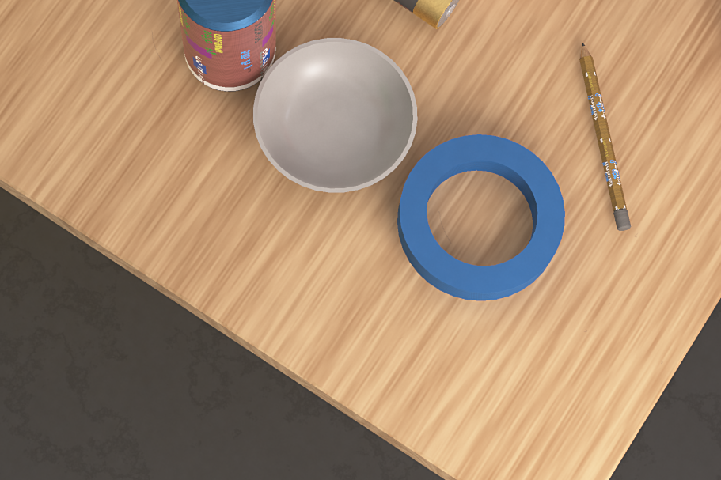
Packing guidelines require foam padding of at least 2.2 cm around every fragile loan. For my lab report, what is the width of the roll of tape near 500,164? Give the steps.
Distance ~ 120.0 cm
Edges: (400, 197), (561, 237)
Apparent size = sqrt((561 - 400)**2 + (237 - 197)**2) = 166 px
Focal length ~ 1750 px
Actual size = distance * apparent size / focal length = 120.0 * 166 / 1750 = 11.4 cm
